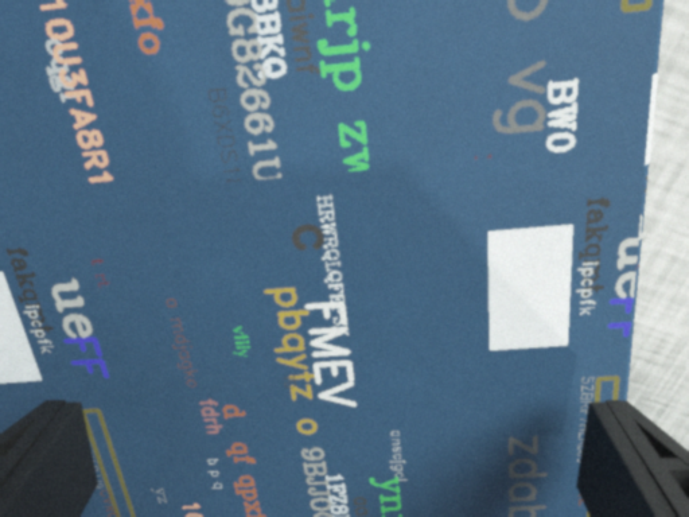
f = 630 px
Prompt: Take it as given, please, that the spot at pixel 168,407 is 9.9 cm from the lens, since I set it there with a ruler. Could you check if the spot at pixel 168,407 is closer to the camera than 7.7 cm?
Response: Nope.

